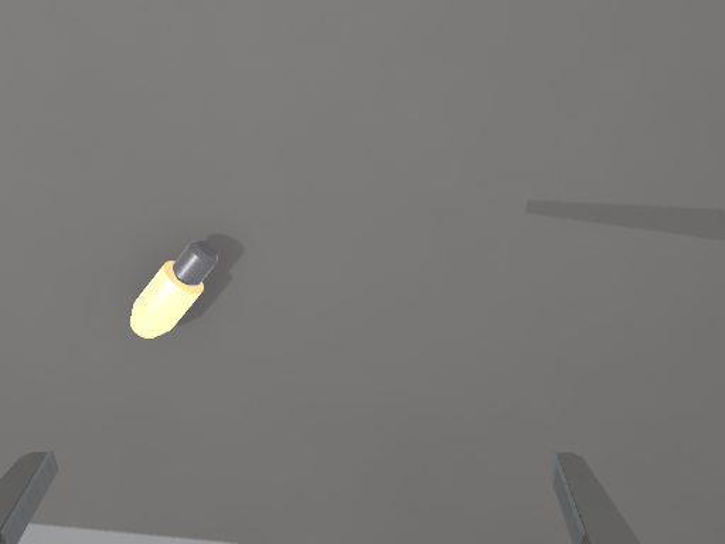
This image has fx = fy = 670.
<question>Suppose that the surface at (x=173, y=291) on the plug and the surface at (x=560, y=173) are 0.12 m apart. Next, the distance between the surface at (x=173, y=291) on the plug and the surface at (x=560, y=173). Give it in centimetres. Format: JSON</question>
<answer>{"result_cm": 12}</answer>
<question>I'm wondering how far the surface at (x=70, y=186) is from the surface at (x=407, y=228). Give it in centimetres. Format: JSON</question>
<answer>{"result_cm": 10.1}</answer>
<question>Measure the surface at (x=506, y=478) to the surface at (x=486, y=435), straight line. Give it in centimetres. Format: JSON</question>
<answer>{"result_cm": 2.2}</answer>
